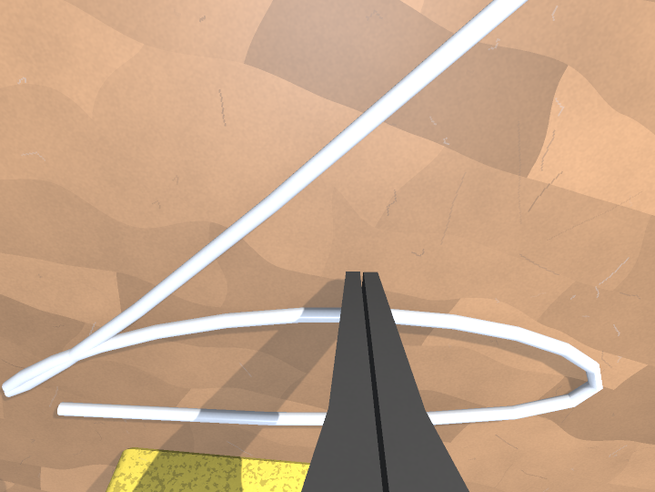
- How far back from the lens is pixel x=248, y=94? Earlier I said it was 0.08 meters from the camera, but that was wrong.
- 0.095 meters
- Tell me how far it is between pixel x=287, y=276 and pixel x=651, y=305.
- 0.102 meters
